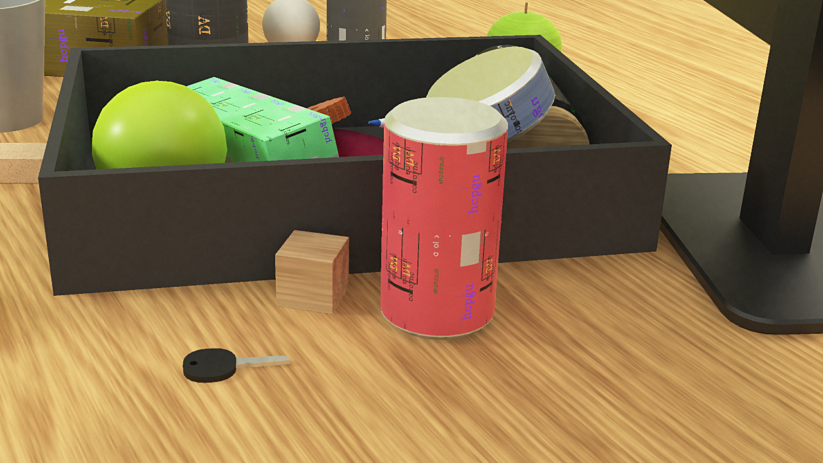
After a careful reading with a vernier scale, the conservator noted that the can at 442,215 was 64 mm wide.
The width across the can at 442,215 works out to 64 mm.
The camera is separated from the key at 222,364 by 554 mm.
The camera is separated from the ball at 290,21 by 1042 mm.
